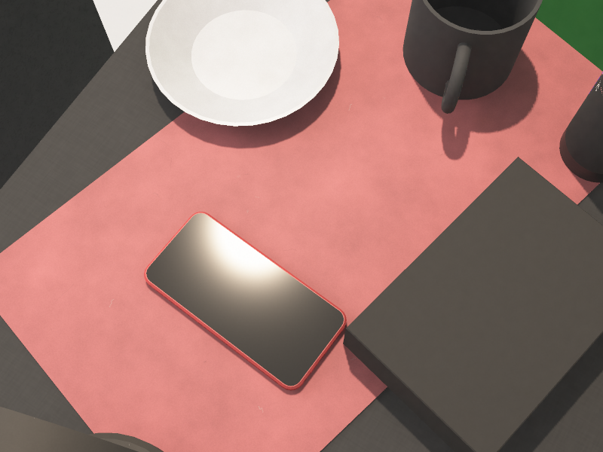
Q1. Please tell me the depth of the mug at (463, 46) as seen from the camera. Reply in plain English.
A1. The distance between the lens and the mug at (463, 46) is 53.8 cm.

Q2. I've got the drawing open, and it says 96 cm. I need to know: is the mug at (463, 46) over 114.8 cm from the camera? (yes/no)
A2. No

